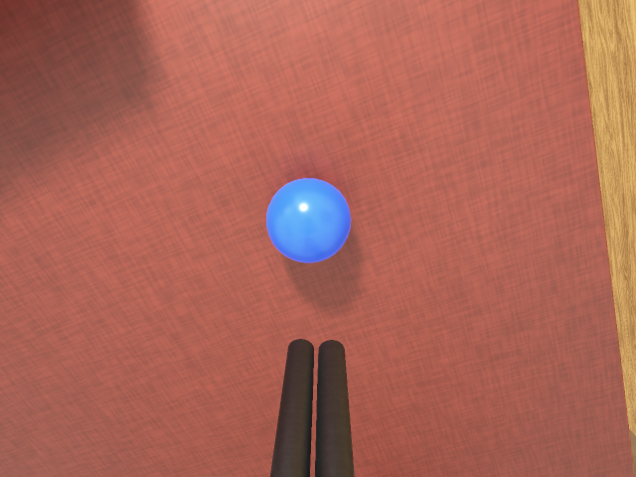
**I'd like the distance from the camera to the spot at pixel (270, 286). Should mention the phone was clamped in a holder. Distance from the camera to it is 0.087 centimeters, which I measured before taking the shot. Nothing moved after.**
I think there's been a mix-up: it looks like 22.8 centimeters, not 0.087 centimeters.

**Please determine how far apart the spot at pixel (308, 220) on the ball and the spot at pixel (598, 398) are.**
They're about 24.9 centimeters apart.

